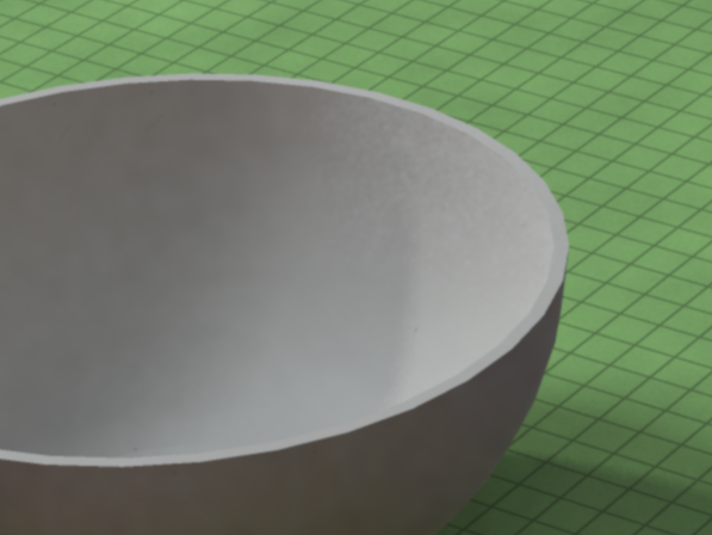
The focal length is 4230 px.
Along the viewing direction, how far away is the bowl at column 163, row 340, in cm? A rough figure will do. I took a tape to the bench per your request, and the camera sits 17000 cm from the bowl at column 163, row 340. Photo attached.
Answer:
That 17000 cm doesn't fit this picture. I'd estimate 92 cm.
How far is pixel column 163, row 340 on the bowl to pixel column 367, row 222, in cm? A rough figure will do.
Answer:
5 cm
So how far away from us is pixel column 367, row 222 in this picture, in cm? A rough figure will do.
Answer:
91 cm
